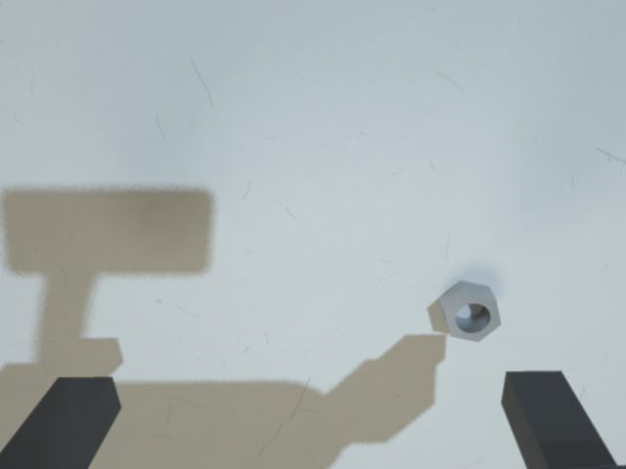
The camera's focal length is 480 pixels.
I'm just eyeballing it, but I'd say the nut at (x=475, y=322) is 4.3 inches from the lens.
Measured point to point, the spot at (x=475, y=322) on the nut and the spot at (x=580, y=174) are 2.2 inches apart.
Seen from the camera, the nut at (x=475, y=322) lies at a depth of 5.9 inches.
